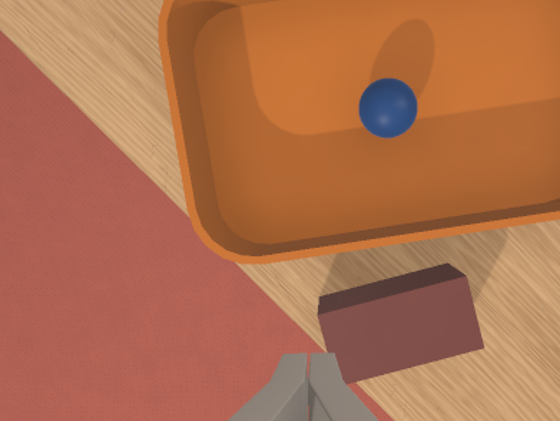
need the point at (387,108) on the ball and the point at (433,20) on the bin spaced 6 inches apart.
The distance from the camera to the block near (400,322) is 12 inches.
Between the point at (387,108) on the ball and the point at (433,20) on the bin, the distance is 4 inches.
